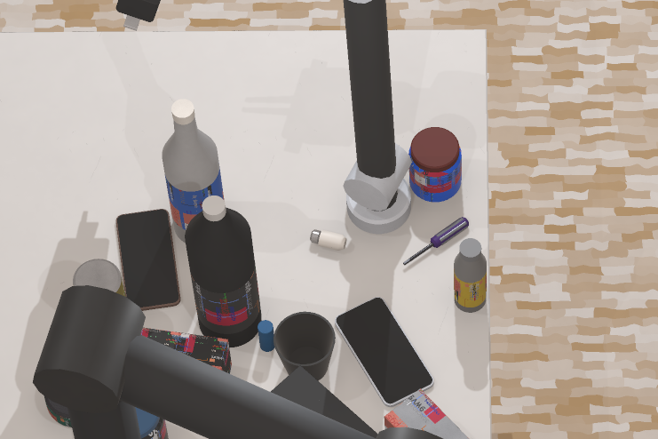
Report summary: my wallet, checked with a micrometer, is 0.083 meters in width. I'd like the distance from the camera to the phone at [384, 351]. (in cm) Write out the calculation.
Real size ≈ 7.7 cm
Edge pixels: (360, 366), (407, 337)
Size in pixels = √((407 - 360)² + (366 - 337)²) = 55 px
Focal length ≈ 2890 px
Distance = focal length · real size / size in pixels = 2890 · 7.7 / 55 = 404.6 cm
